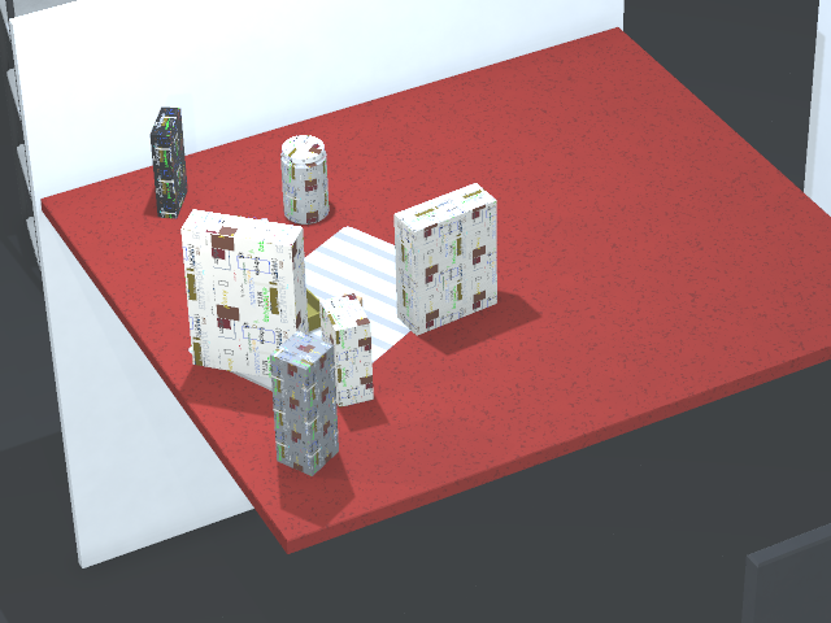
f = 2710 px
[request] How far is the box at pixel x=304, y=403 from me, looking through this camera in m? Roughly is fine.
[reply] 4.3
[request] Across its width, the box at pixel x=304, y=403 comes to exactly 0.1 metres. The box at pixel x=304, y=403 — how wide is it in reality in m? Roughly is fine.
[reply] 0.1
